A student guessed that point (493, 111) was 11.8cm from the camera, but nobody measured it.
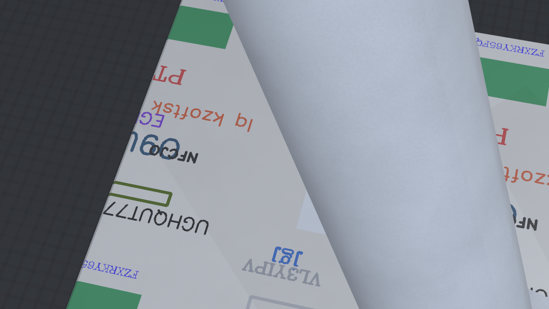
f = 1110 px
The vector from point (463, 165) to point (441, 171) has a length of 0.9cm.
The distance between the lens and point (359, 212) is 37.6cm.
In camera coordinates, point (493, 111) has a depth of 89.3cm.
